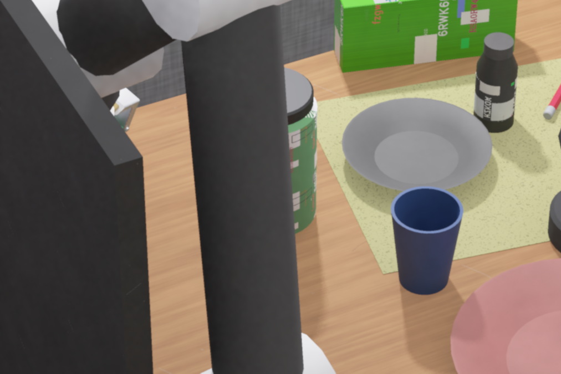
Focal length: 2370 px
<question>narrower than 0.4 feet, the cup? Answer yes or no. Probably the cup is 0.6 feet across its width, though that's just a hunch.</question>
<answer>yes</answer>
